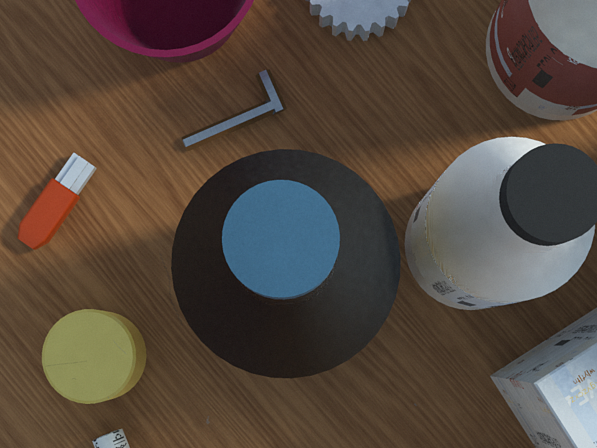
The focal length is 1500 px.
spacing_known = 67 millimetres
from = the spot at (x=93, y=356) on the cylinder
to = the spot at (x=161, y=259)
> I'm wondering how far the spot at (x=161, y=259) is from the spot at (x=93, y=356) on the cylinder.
67 millimetres.
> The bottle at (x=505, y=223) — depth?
474 millimetres.
